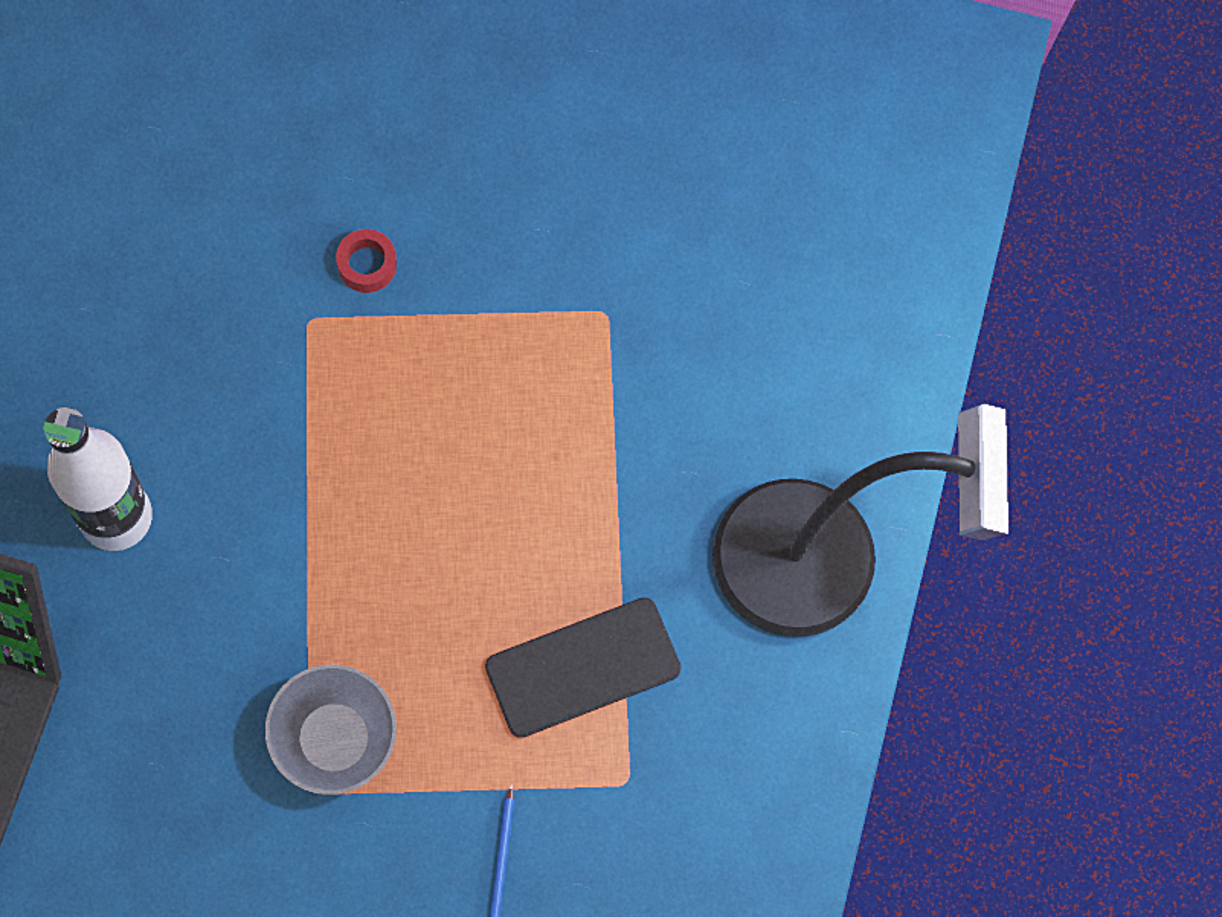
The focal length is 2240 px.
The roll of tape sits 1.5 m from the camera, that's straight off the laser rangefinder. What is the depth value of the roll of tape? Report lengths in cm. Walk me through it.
Depth = 150.0 cm (as stated)
Answer: 150.0 cm
